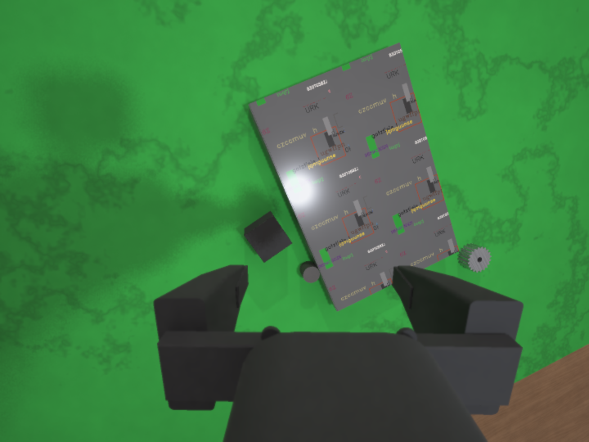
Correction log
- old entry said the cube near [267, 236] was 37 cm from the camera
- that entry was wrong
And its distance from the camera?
27.6 cm
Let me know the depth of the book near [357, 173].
29.4 cm
